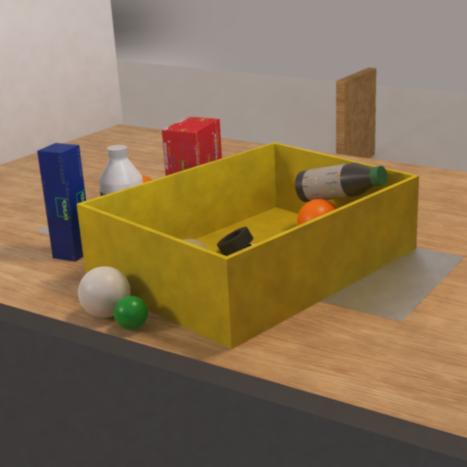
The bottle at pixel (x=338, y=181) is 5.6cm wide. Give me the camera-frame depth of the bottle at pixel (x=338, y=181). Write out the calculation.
True size ≈ 5.6 cm (as stated)
Edges: (338, 164), (343, 197)
Size in pixels = √((343 - 338)² + (197 - 164)²) = 33 px
Focal length ≈ 810 px
Depth = focal length · true size / size in pixels = 810 · 5.6 / 33 = 137.5 cm
